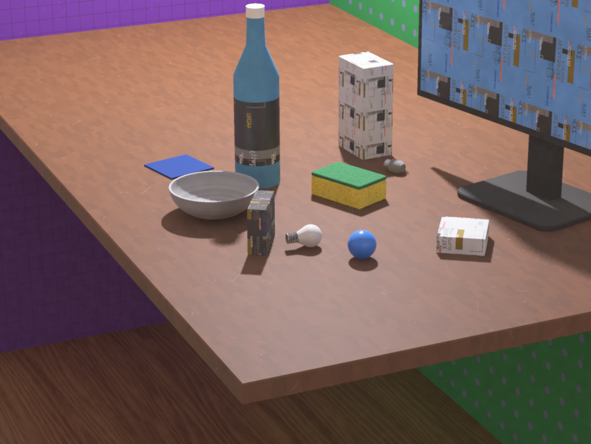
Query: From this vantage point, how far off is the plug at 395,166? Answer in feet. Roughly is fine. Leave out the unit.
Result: 9
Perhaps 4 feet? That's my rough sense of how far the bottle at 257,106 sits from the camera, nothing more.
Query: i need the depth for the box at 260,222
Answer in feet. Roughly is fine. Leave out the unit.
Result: 8
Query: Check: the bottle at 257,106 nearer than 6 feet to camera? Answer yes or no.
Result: no
